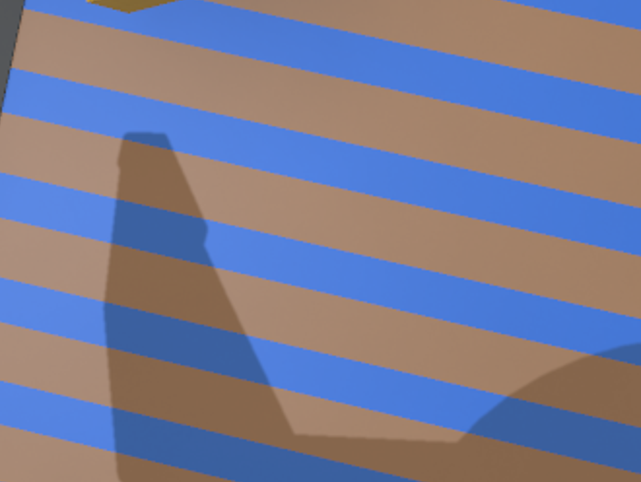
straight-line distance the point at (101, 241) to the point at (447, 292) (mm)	69
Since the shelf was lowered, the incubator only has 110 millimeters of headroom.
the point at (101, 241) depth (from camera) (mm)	230
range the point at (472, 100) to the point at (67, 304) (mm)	90
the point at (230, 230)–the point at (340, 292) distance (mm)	25
